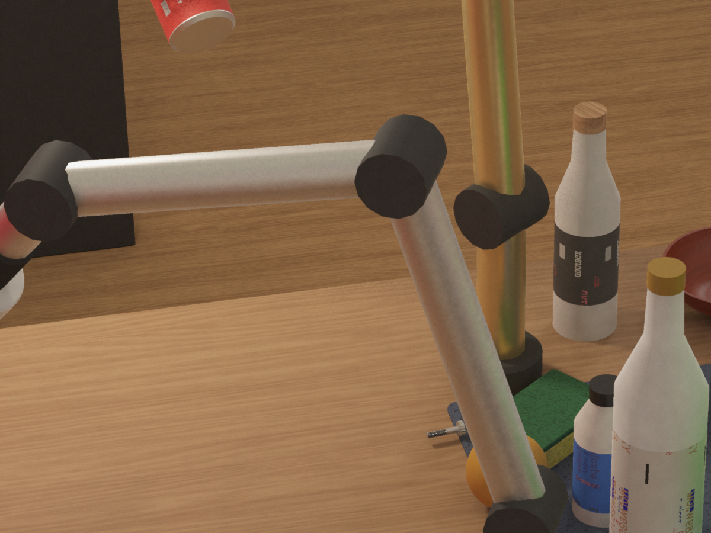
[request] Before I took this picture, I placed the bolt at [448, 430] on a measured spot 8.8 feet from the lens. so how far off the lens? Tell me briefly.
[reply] Based on your figure, 8.8 feet.
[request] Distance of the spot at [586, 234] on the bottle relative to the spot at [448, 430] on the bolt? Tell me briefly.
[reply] 0.7 feet
